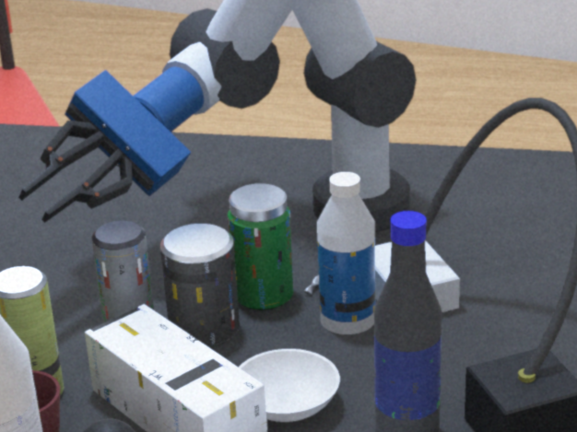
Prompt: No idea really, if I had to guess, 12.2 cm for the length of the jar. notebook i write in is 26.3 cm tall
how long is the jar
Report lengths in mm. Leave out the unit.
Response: 134

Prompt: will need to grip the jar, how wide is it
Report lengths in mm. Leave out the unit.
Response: 59

